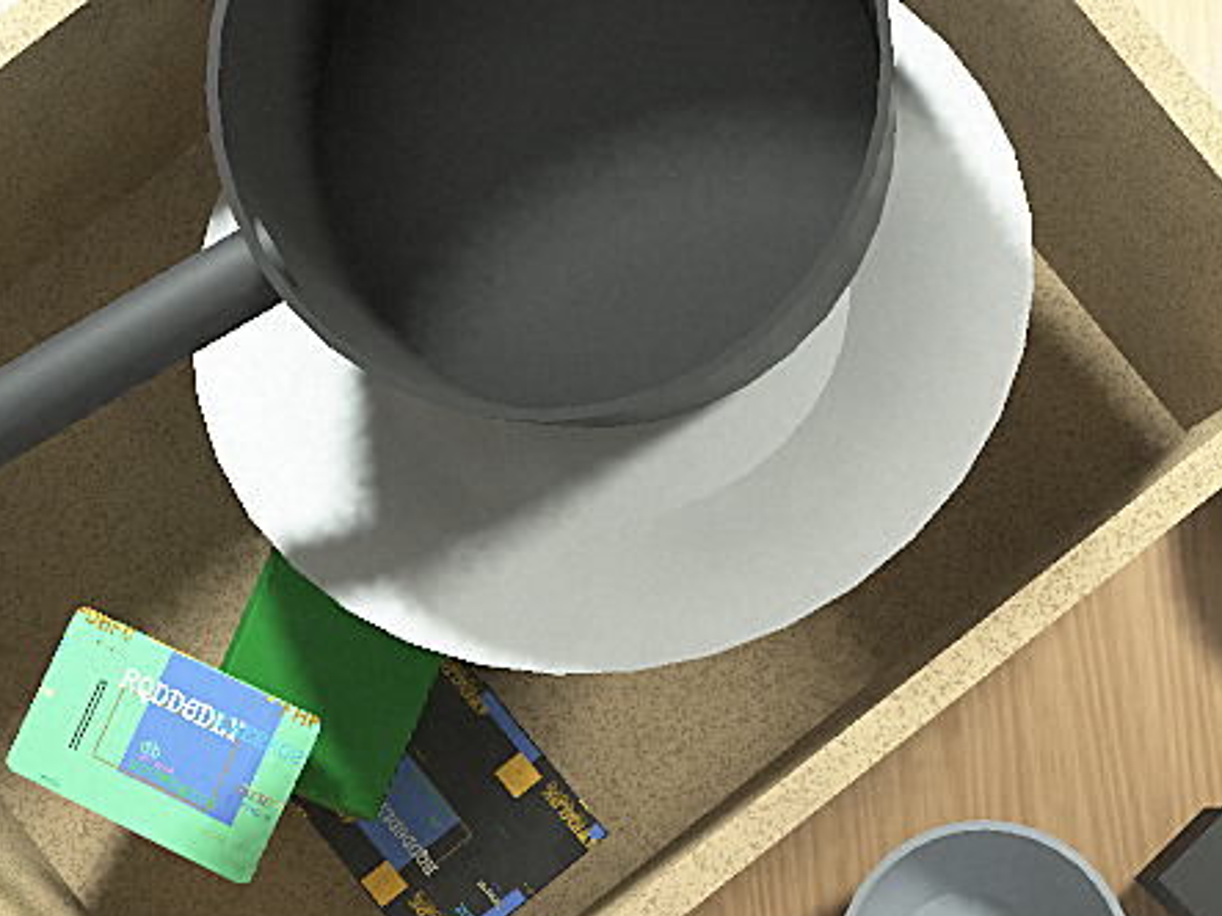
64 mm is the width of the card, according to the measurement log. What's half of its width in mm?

32 millimeters.

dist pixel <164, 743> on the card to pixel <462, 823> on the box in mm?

120 millimeters.

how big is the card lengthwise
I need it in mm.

102 millimeters.

